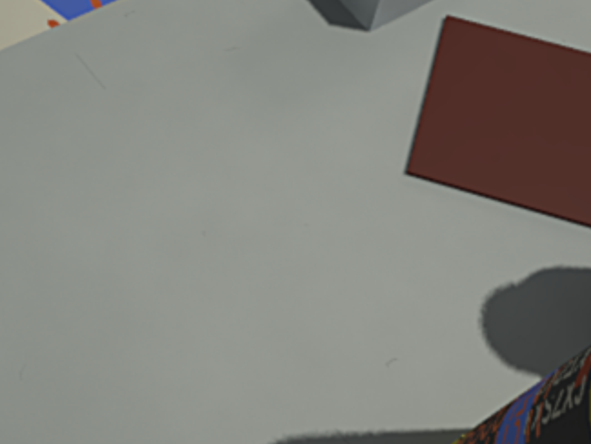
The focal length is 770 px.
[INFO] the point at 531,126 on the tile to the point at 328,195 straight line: 8.4 centimetres.
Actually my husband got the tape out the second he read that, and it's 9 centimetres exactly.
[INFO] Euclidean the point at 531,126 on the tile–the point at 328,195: 9 centimetres.
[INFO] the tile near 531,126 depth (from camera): 32.2 centimetres.
